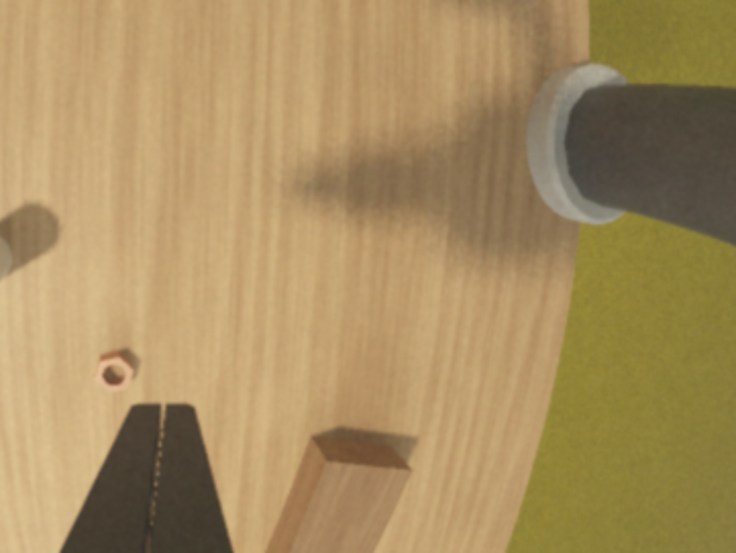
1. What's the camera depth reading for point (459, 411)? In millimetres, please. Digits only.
332
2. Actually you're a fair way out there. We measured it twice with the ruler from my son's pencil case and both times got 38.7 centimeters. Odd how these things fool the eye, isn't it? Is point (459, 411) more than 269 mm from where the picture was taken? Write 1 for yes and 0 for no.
1
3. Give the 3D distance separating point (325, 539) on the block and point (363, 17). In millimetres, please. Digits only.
307
